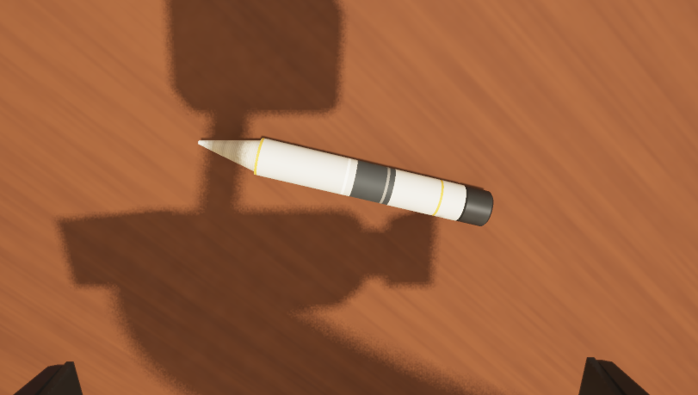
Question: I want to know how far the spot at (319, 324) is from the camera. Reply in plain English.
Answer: 23.7 centimeters or so.

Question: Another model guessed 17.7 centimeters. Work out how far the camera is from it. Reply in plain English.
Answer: 23.7 centimeters, roughly.

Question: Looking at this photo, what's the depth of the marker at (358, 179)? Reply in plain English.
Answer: 19 centimeters or so.

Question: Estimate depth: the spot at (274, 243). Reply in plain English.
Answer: Approximately 21.9 centimeters.

